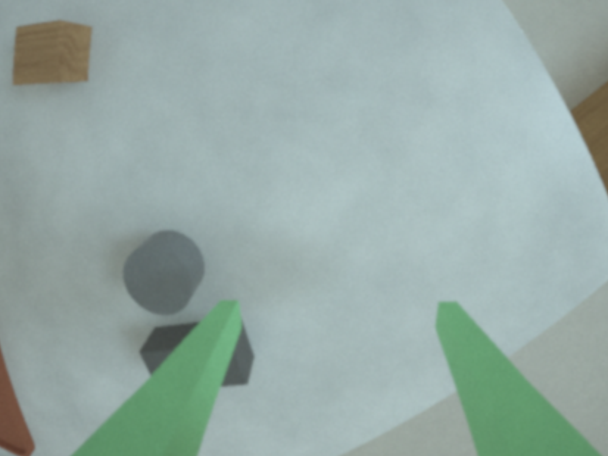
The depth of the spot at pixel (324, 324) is 216mm.
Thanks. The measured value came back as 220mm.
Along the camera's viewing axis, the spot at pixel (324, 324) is 220mm out.
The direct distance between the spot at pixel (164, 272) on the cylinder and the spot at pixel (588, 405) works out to 1989mm.
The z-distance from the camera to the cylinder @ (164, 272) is 188mm.
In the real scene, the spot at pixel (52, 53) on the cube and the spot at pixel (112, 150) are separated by 62mm, point to point.
